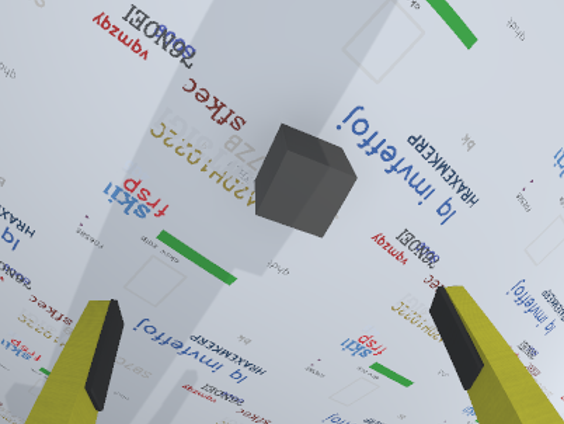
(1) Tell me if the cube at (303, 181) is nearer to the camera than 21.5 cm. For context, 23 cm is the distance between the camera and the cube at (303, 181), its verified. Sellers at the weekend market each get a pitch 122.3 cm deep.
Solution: No
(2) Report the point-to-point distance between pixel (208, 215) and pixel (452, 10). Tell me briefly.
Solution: The direct distance between pixel (208, 215) and pixel (452, 10) works out to 21 cm.
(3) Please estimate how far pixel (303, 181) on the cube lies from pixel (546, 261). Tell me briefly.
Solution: As the crow flies, pixel (303, 181) on the cube to pixel (546, 261) is 26.9 cm.
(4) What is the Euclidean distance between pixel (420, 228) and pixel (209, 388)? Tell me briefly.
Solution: From pixel (420, 228) to pixel (209, 388) it is 25.2 cm.
